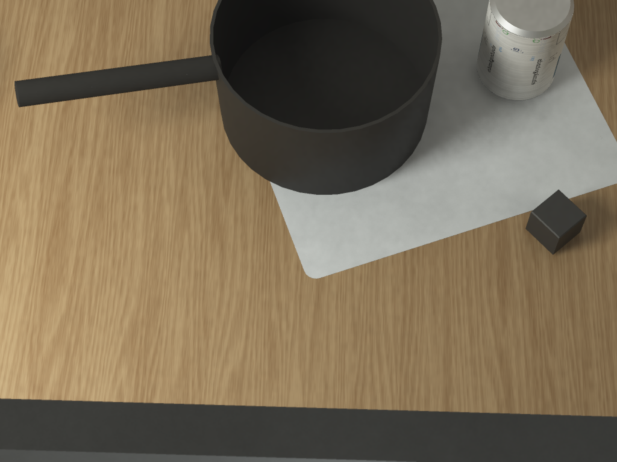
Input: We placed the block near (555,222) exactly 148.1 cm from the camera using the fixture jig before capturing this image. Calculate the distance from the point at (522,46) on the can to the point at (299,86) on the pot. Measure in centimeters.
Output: It comes to 27.5 cm.
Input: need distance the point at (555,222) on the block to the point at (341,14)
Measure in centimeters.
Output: Straight line: 38.1 cm.
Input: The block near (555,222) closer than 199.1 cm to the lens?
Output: Yes
